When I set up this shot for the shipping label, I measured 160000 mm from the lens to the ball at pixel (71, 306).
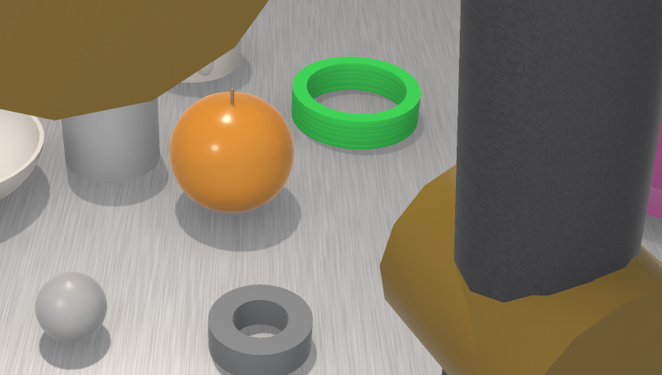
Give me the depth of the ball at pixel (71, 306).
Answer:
Roughly 615 mm. The 160000 mm figure must have the wrong number or unit.
